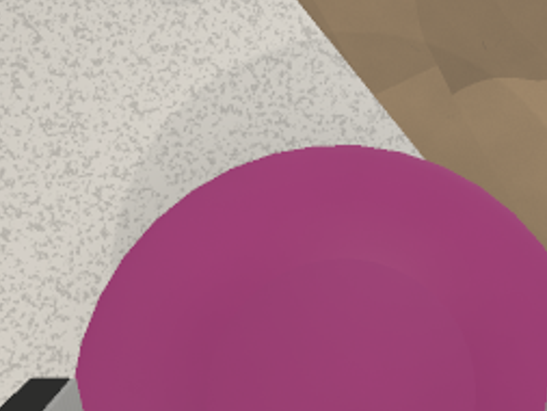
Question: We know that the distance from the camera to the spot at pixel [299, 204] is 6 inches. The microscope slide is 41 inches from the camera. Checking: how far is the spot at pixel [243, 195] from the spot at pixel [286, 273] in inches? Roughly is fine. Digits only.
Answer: 1

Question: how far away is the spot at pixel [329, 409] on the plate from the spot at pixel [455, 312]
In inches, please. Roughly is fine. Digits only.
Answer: 2

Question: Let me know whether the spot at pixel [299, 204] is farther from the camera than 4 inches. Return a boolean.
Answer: true

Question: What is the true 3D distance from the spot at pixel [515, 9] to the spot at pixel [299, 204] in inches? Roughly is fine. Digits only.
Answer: 4

